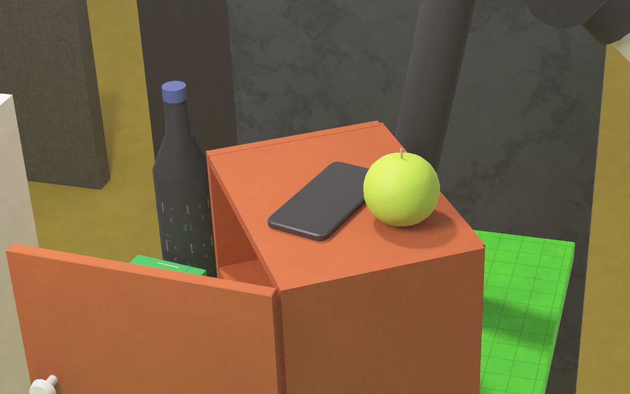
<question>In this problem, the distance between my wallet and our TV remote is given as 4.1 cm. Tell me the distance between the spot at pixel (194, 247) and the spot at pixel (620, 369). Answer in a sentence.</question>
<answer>I get 139.3 cm.</answer>
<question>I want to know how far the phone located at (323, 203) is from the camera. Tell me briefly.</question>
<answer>About 124.6 cm from the camera.</answer>
